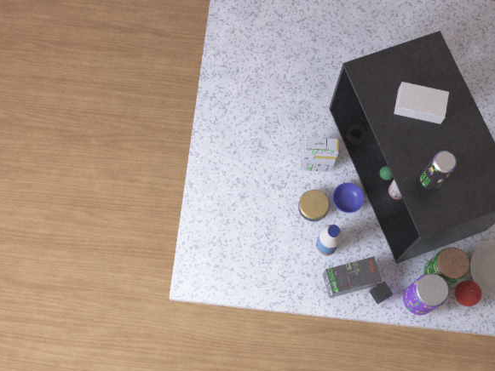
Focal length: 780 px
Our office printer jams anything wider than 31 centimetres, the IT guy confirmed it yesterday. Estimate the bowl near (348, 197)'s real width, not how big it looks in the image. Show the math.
Depth: about 215.6 cm
Edges: (332, 197), (363, 197)
Apparent span = 363 - 332 = 31 px
True span = depth * apparent span / focal length = 215.6 * 31 / 780 = 8.6 cm
